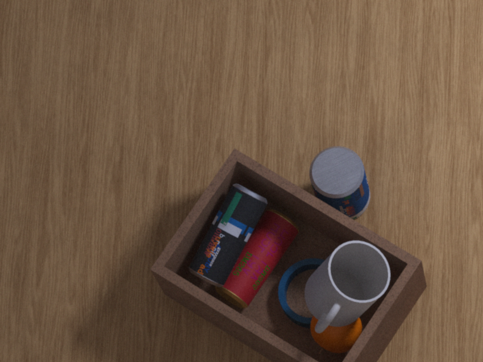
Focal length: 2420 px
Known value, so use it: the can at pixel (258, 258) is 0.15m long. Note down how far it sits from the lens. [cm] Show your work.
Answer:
Physical span ≈ 15.0 cm (from the question)
Endpoints: (228, 301), (286, 216)
Apparent span = √((286 - 228)² + (301 - 216)²) = 103 px
Depth = focal length · physical span / apparent span = 2420 · 15.0 / 103 = 352.4 cm
